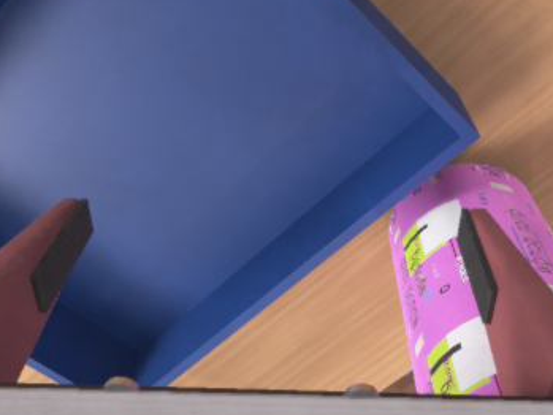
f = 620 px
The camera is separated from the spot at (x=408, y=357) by 26.5 centimeters.
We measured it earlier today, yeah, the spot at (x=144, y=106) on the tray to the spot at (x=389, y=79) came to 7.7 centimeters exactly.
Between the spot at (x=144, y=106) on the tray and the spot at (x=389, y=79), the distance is 7.7 centimeters.
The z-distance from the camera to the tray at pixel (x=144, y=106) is 19.6 centimeters.
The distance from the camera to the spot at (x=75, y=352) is 23.3 centimeters.
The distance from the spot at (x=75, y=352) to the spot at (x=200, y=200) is 7.5 centimeters.
